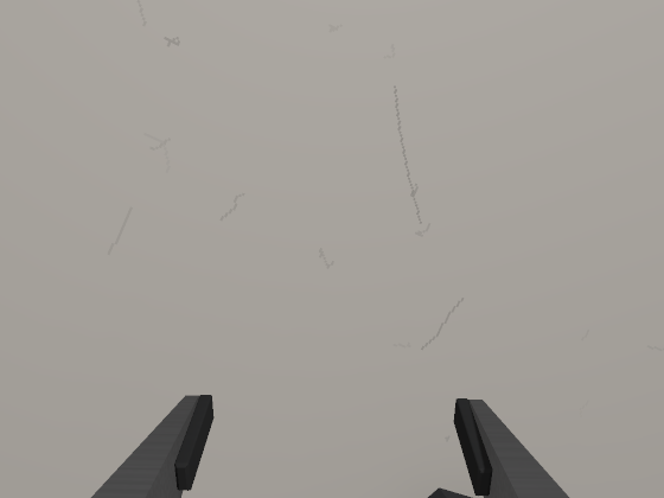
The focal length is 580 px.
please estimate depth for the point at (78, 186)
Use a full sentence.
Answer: The camera is separated from the point at (78, 186) by 4.7 in.
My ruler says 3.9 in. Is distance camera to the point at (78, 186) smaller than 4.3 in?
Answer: Yes.
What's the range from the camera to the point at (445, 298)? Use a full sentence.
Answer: The point at (445, 298) sits 4.5 in from the camera.
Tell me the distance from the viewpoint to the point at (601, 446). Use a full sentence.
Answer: Measured from the camera, the point at (601, 446) is 5 in away.
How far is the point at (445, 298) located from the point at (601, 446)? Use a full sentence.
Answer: The vector from the point at (445, 298) to the point at (601, 446) has a length of 2 in.
